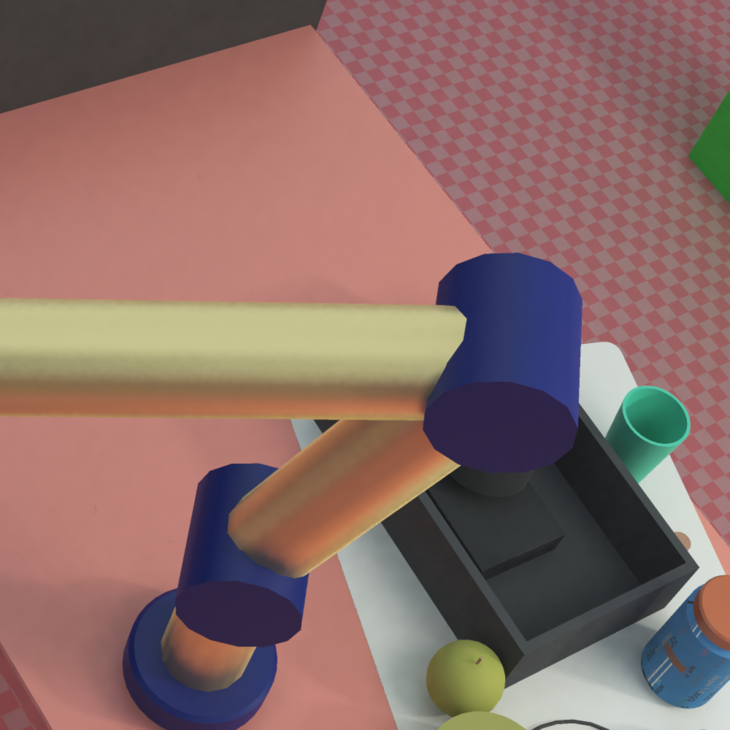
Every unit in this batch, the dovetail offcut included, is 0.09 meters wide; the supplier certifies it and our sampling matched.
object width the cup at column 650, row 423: 0.08 meters
